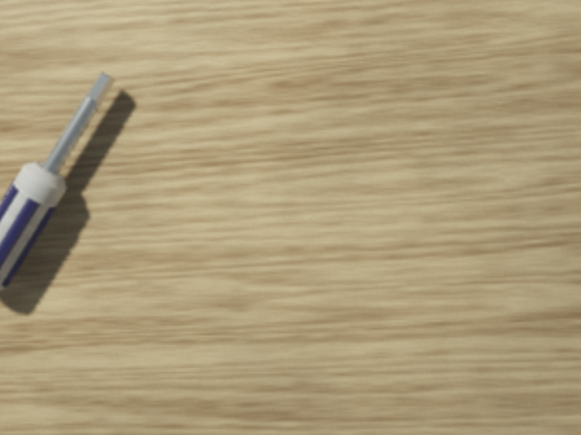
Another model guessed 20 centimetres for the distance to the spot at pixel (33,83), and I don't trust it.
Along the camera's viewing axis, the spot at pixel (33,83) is 23.9 centimetres out.
